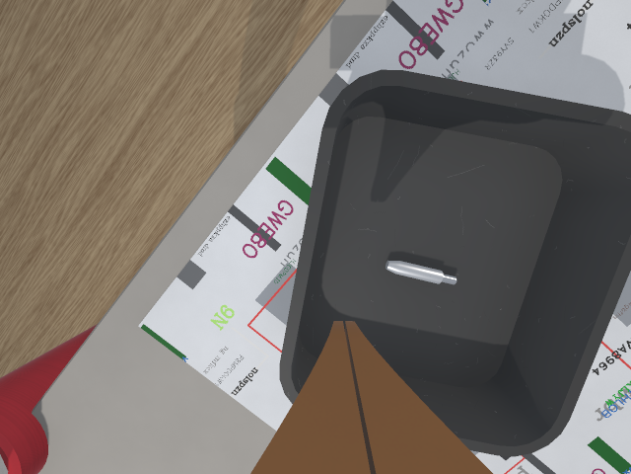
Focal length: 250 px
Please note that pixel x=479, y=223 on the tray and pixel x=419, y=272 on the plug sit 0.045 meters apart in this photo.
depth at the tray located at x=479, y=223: 0.143 meters
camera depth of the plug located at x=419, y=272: 0.141 meters
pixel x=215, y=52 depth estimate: 0.672 meters
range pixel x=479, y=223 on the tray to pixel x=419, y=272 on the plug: 0.045 meters
